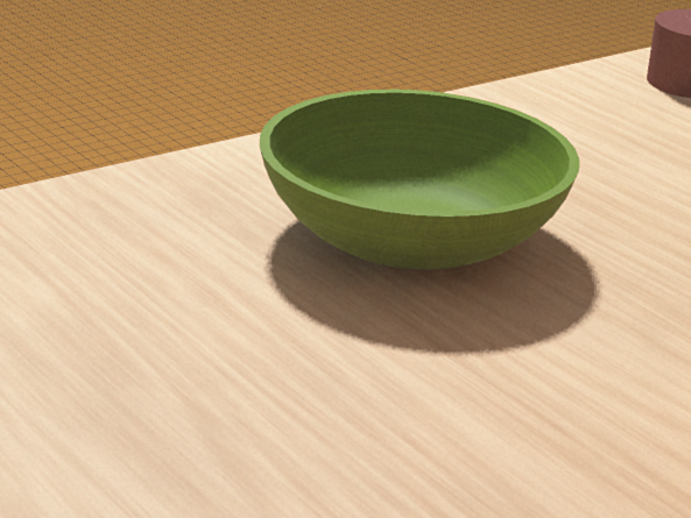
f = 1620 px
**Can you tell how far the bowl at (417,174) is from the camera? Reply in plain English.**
The bowl at (417,174) sits about 516 mm away.

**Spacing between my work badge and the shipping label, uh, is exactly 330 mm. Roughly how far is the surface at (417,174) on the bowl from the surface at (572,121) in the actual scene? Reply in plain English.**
I'd say 94 mm.

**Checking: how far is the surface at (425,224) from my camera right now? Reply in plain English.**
438 mm.

